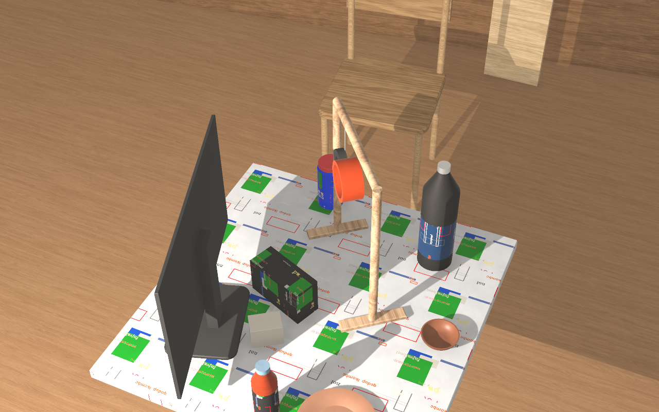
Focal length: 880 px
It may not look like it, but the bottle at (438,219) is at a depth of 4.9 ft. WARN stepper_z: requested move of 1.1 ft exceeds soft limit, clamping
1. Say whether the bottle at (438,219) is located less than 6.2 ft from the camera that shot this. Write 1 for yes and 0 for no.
1
